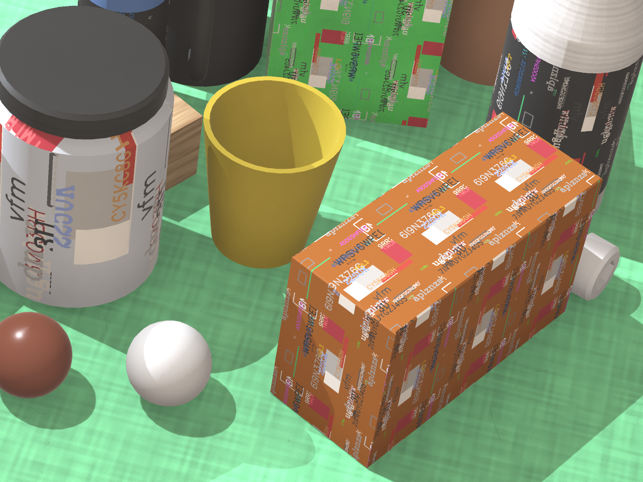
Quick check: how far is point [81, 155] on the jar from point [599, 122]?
Roughly 269 mm.
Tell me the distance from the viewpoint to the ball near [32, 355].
Roughly 1026 mm.
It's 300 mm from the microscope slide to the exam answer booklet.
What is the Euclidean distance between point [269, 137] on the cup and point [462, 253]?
Roughly 156 mm.
